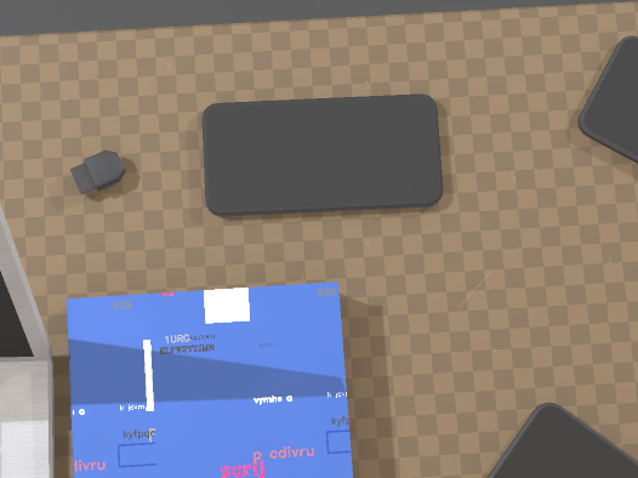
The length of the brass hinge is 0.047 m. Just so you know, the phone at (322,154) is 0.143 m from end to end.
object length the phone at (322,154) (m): 0.143
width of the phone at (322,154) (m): 0.07
